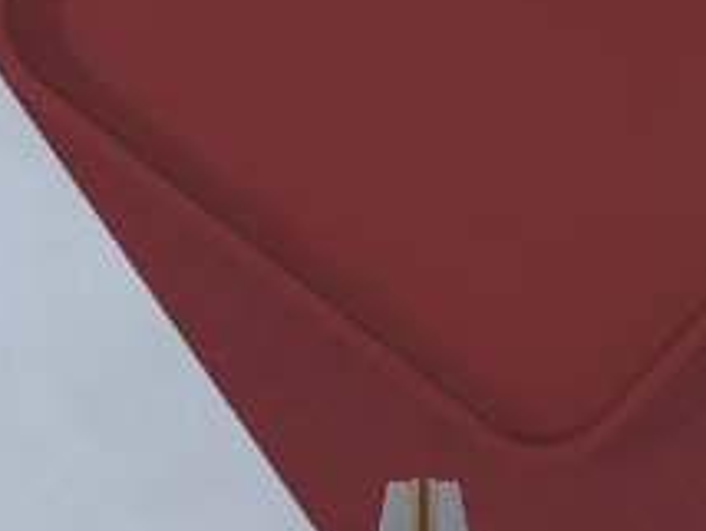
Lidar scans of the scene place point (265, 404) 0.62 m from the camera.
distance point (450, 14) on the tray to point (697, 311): 0.21 m
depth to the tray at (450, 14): 0.546 m
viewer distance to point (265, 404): 0.62 m
